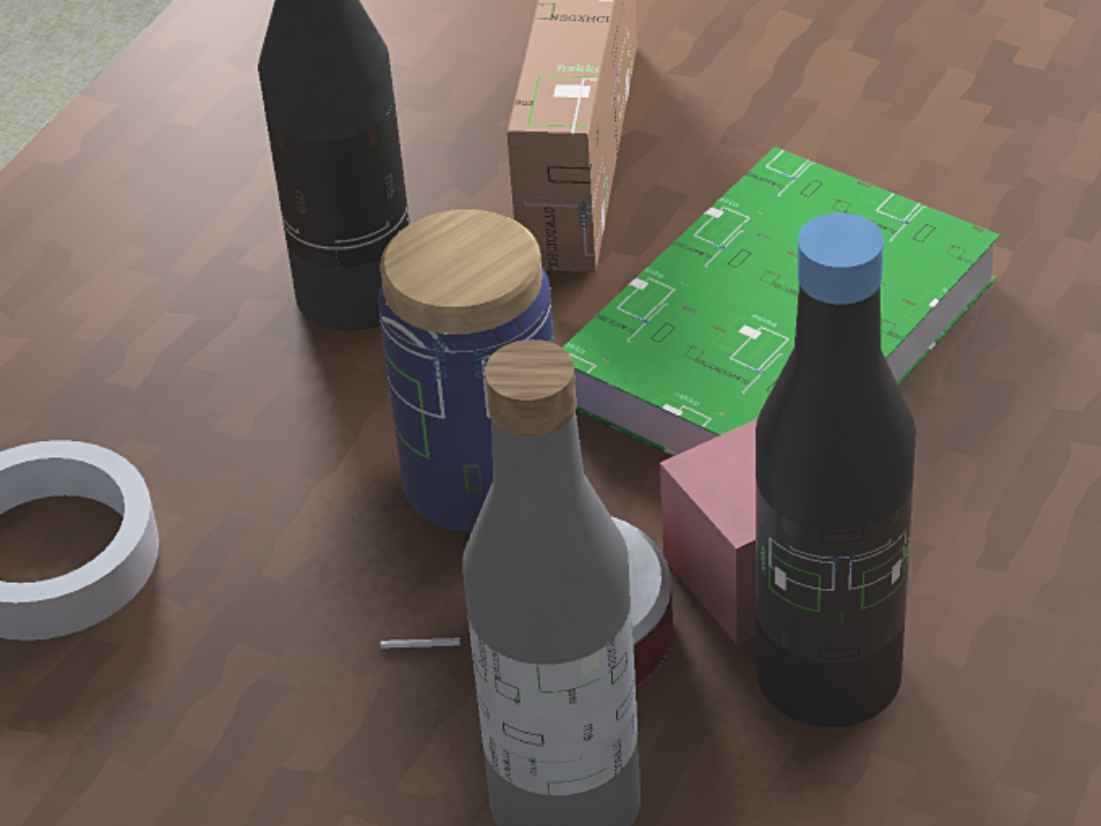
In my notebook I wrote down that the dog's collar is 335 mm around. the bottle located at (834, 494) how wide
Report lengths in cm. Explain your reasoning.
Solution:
Distance ≈ 94.3 cm
Edges: (756, 469), (913, 469)
Size in pixels = 913 − 756 = 157 px
Focal length ≈ 2520 px
Real size = distance × size in pixels ÷ focal length = 94.3 × 157 ÷ 2520 = 5.9 cm
